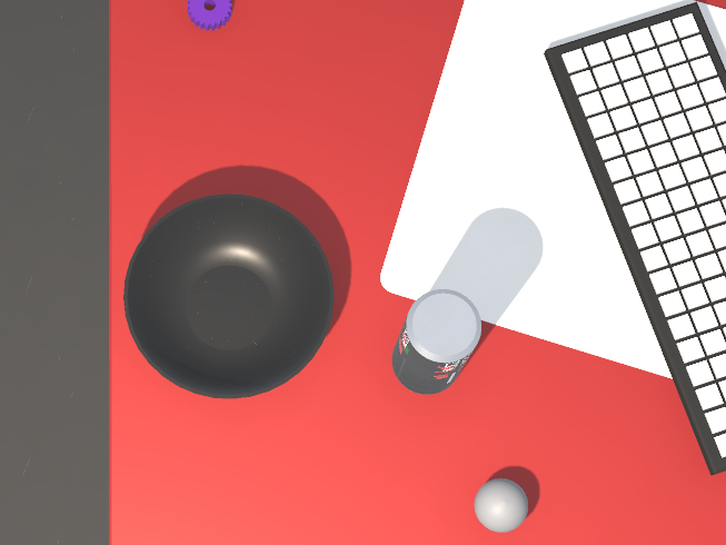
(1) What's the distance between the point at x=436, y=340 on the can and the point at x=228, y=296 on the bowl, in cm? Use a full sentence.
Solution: The point at x=436, y=340 on the can and the point at x=228, y=296 on the bowl are 21 cm apart.
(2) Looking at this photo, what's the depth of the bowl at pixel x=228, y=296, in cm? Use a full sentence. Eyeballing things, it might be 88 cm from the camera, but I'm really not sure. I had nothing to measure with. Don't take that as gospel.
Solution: The distance from the camera to the bowl at pixel x=228, y=296 is 142 cm.
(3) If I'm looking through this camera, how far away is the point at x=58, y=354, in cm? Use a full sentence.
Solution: The camera sees the point at x=58, y=354 at a depth of 201 cm.
